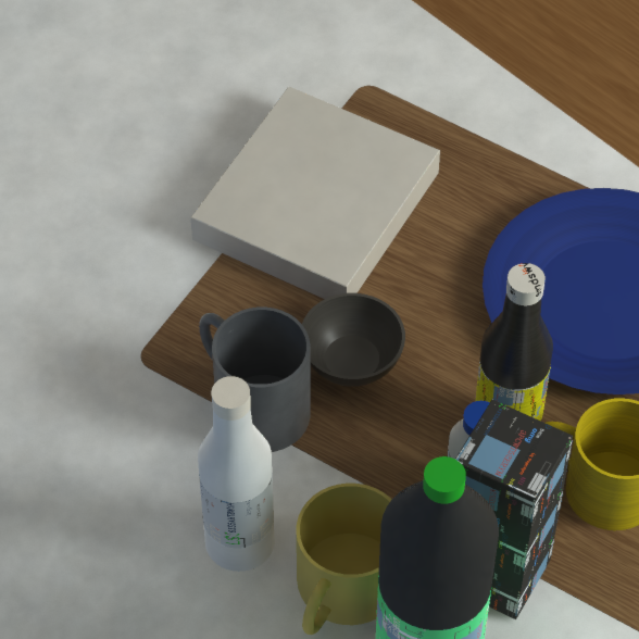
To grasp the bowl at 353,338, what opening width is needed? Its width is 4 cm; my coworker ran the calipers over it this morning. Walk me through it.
Actual size ≈ 4.0 cm (as stated)
Answer: 4.0 cm
